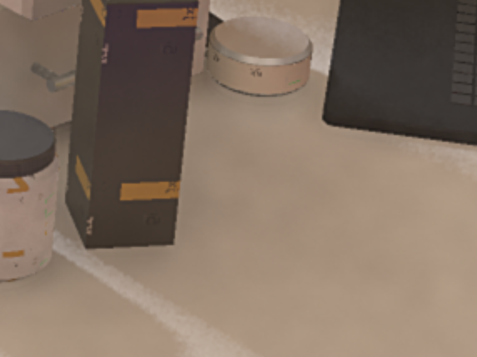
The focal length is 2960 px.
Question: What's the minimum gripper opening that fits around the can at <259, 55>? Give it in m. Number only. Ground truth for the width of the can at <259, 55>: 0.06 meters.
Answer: 0.06

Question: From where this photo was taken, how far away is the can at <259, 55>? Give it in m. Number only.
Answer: 1.71

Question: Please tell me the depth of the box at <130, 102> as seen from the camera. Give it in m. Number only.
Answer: 1.52

